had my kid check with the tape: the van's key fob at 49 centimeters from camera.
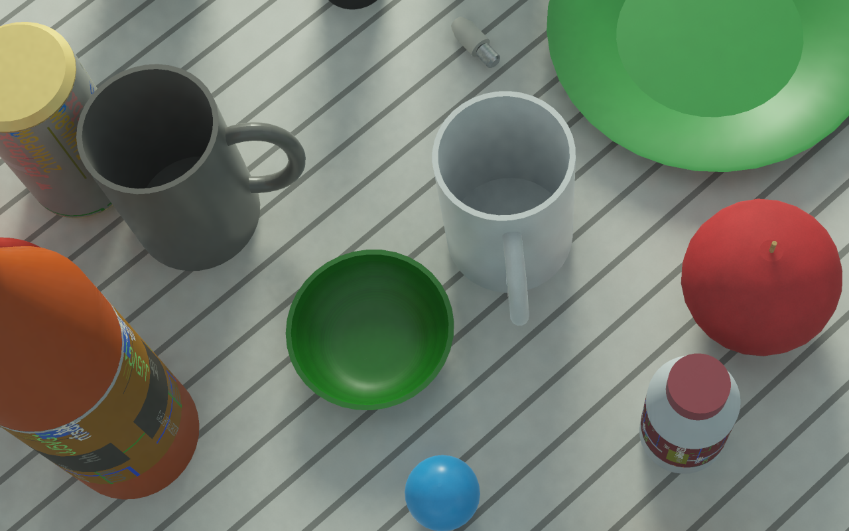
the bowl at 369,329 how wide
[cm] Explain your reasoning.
Depth ≈ 75.9 cm
Opposite edges: (286, 329), (453, 329)
Size in pixels = 453 - 286 = 167 px
Focal length ≈ 1380 px
Physical size = depth × size in pixels / focal length = 75.9 × 167 / 1380 = 9.2 cm
